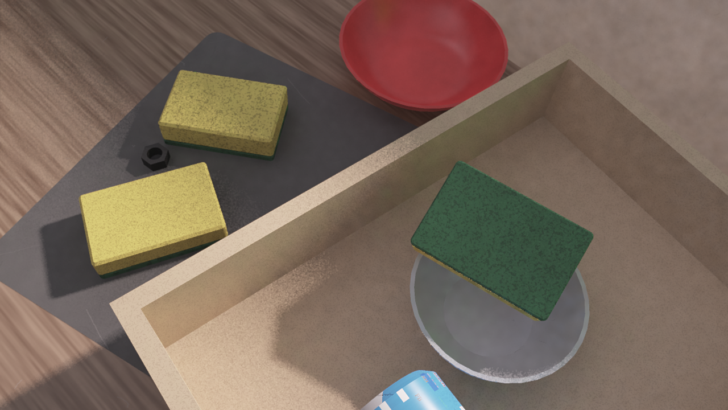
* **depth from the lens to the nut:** 53.7 centimeters
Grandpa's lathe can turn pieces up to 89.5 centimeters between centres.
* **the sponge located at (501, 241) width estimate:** 6.6 centimeters
